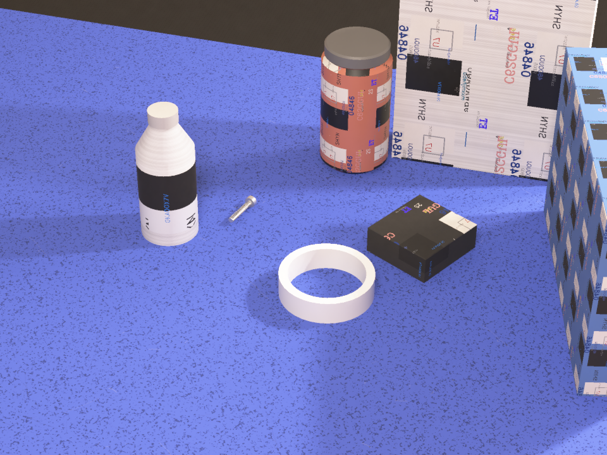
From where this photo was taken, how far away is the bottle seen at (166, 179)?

1.36 m.

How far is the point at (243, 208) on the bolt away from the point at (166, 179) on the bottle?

Straight line: 0.12 m.

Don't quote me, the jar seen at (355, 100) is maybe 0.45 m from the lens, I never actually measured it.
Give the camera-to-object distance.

Roughly 1.45 m from the viewpoint.

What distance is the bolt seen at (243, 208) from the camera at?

Looks like 1.45 m.

